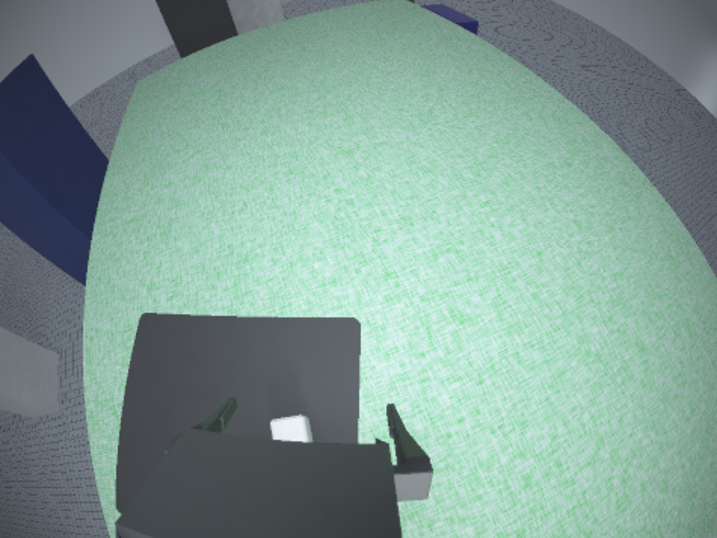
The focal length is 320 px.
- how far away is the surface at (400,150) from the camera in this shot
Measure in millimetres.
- 449 mm
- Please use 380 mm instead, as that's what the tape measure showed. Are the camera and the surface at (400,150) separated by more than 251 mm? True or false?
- true
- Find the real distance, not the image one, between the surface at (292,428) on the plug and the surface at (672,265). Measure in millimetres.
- 466 mm
